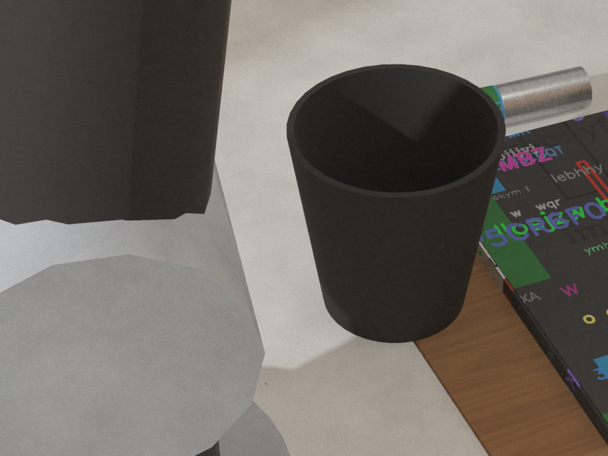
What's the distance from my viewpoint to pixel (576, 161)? Looks like 0.805 metres.
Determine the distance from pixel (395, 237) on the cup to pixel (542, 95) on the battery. 0.19 metres
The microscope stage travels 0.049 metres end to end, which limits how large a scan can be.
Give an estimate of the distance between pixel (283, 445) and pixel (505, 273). I'd say 0.152 metres.
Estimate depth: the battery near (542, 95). The depth is 0.835 metres.
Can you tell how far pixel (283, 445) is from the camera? The depth is 0.646 metres.
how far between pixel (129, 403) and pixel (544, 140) 0.346 metres or so.
